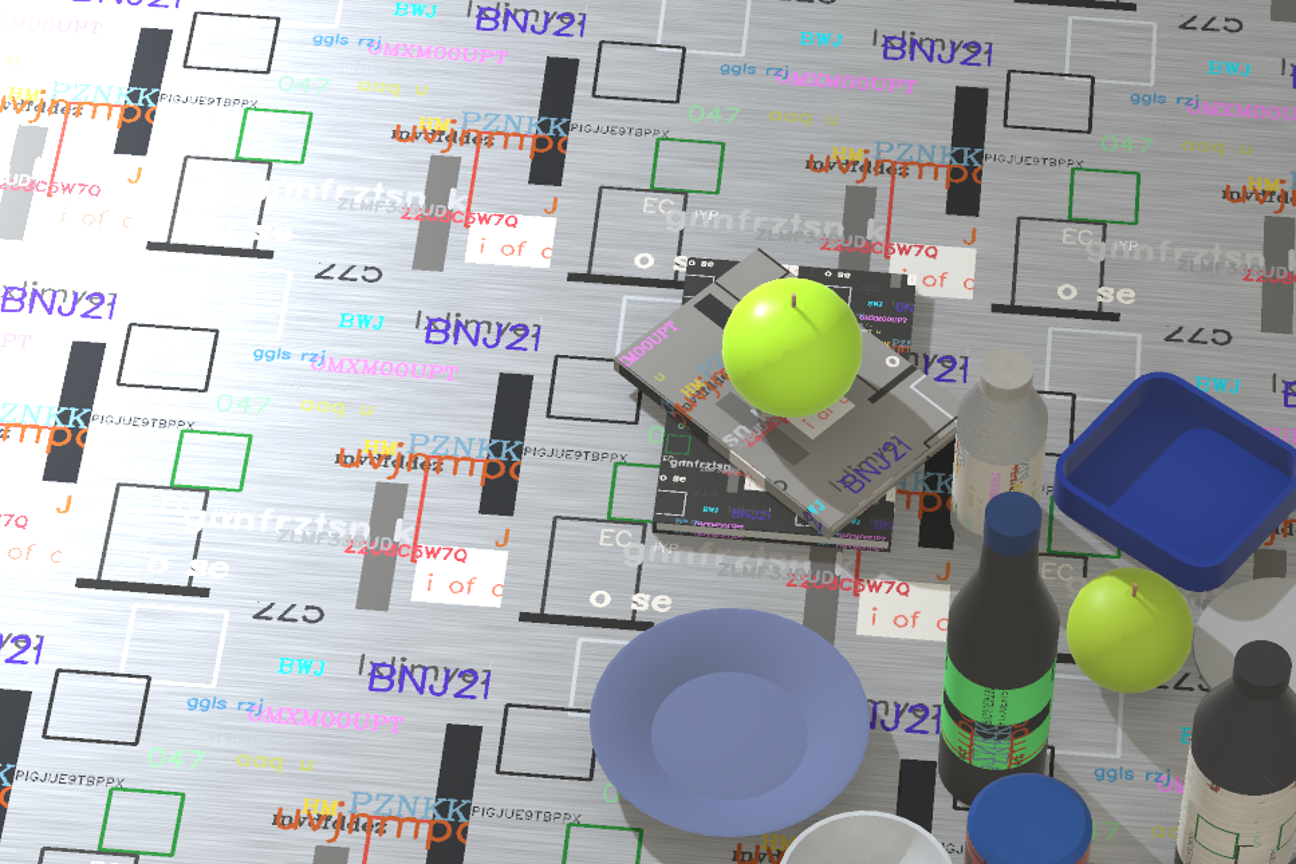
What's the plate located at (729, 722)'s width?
~0.16m

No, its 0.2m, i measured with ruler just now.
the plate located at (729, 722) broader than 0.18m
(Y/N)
Y

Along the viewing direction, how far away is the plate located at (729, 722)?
~3.65m

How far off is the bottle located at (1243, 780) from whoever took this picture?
~3.44m

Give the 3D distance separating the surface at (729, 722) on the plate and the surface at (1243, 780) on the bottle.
~0.41m

